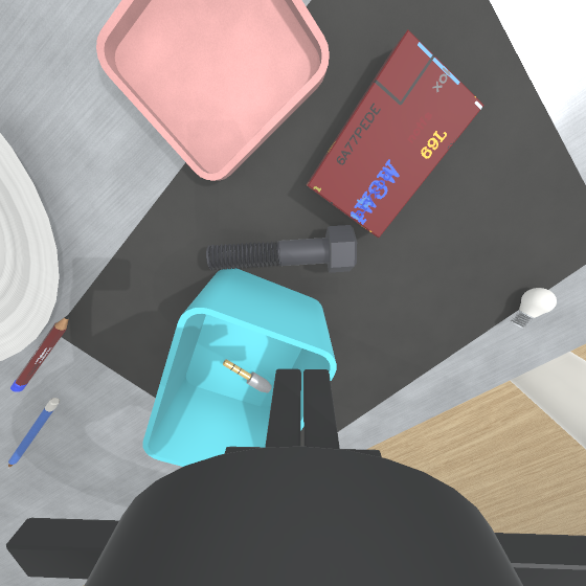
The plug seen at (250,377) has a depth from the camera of 25 cm.
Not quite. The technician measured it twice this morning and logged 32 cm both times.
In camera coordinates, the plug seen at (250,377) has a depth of 32 cm.
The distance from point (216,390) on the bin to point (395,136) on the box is 33 cm.
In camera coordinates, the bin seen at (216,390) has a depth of 34 cm.
